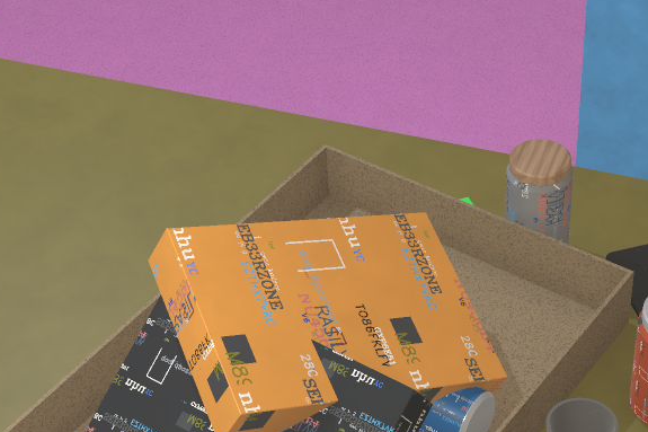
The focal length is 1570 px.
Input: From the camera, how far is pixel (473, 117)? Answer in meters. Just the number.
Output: 3.34
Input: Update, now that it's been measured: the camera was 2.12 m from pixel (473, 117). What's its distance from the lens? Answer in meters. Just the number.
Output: 2.12
